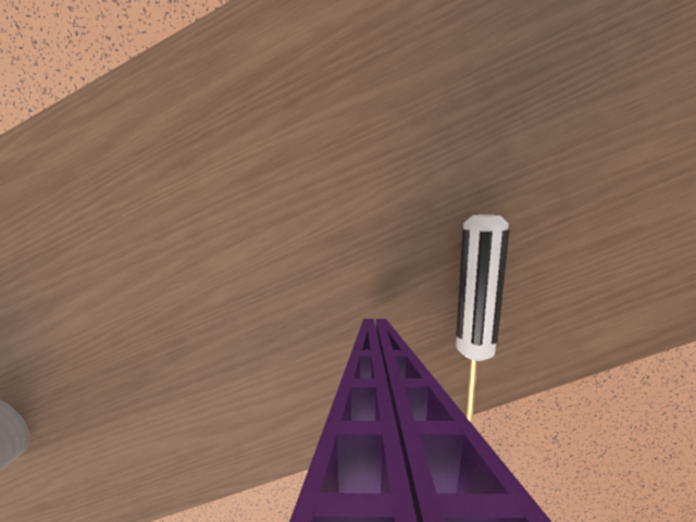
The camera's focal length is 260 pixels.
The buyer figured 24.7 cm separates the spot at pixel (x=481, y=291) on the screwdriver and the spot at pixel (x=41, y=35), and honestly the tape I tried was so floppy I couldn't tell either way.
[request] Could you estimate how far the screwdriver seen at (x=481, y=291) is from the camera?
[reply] 10.8 cm.
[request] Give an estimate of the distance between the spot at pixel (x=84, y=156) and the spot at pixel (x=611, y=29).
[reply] 21.6 cm.
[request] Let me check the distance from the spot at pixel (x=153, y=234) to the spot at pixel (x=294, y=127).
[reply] 8 cm.
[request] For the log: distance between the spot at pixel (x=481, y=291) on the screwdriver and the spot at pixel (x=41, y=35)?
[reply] 20 cm.
